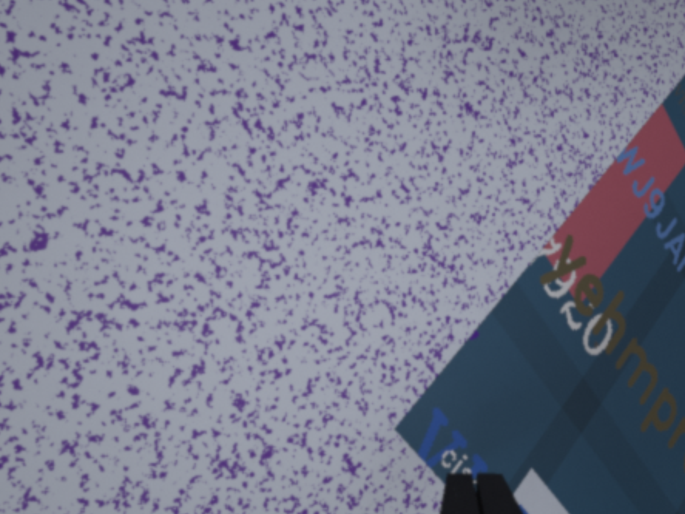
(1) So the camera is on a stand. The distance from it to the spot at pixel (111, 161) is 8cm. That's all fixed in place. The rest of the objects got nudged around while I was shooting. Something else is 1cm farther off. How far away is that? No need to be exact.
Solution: That would be 9cm.
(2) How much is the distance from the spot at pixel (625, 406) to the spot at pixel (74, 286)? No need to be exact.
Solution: Straight line: 11cm.
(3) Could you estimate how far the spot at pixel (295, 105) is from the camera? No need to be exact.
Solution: The depth is 9cm.
